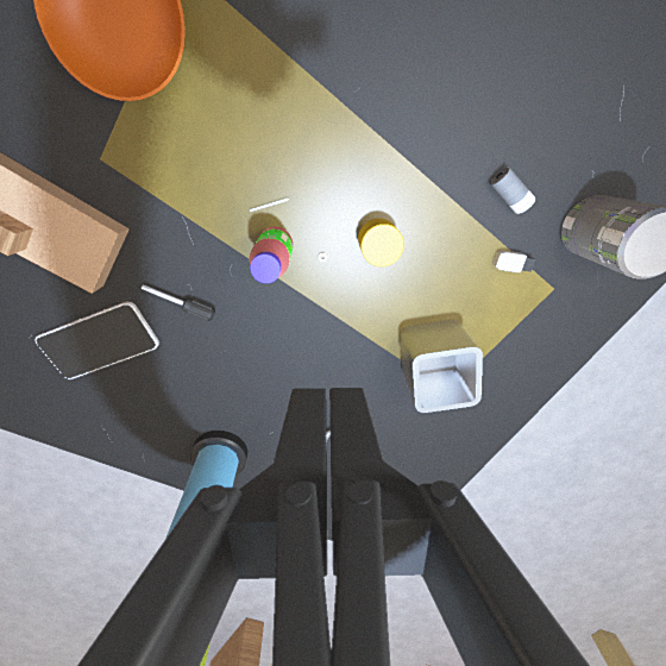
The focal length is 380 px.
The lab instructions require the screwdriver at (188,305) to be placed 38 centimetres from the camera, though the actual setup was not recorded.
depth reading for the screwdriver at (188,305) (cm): 49
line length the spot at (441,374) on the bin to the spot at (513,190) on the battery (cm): 26
